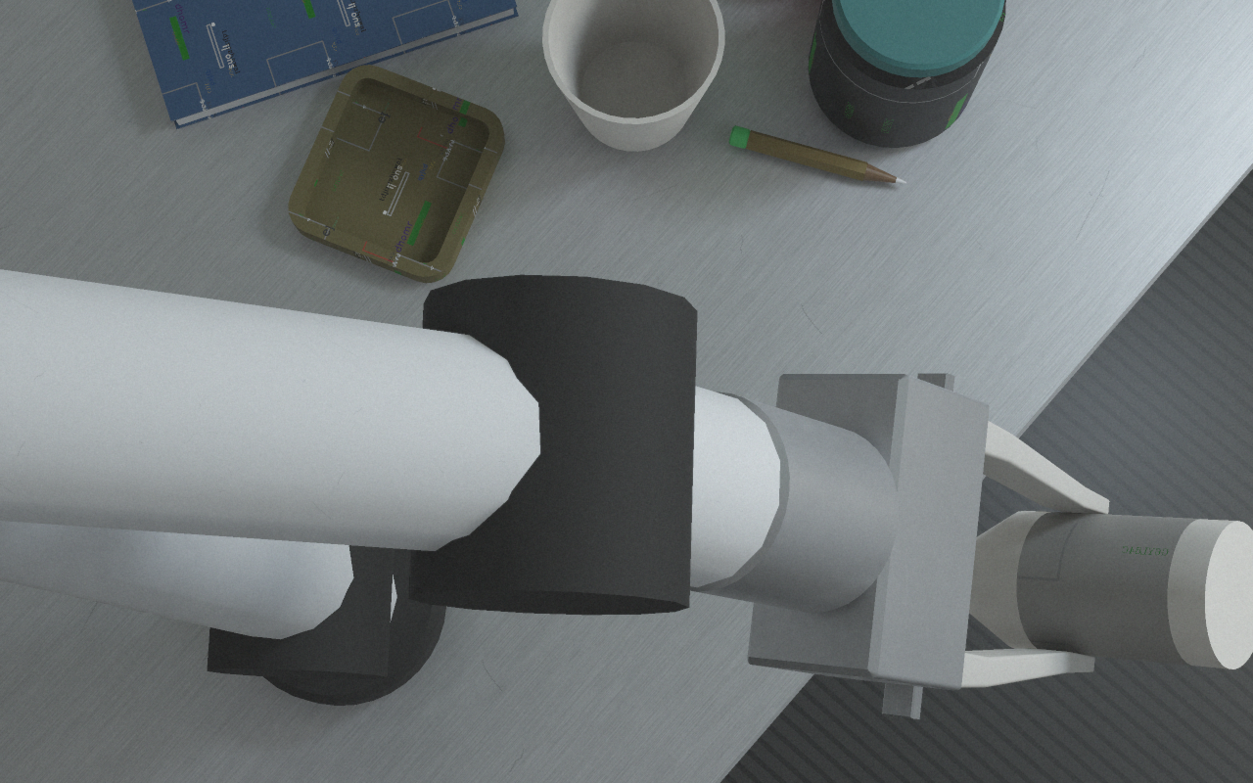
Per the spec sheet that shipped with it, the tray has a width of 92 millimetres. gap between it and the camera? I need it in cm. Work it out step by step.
True size ≈ 9.2 cm (your figure)
Opposite edges: (317, 139), (478, 208)
Size in pixels = √((478 − 317)² + (208 − 139)²) = 175 px
Focal length ≈ 2100 px
Depth = focal length × true size ÷ size in pixels = 2100 × 9.2 ÷ 175 = 110.4 cm
